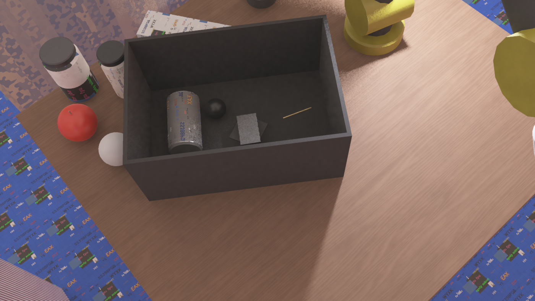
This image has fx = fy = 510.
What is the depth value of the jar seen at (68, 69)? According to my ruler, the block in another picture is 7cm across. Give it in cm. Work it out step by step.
Physical size ≈ 7.2 cm
Edges: (54, 80), (83, 58)
Apparent size = sqrt((83 - 54)^2 + (80 - 58)^2) = 36 px
Depth = focal length * physical size / apparent size = 510 * 7.2 / 36 = 102.0 cm
